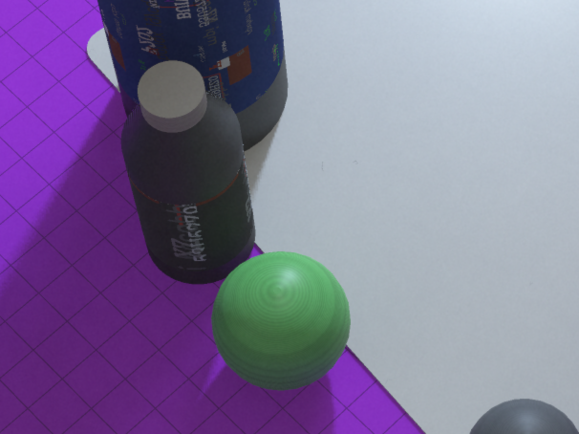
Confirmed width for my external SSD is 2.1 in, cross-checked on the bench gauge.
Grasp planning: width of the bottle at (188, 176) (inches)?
2.1 in
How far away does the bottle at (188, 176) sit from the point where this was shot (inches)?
36 in
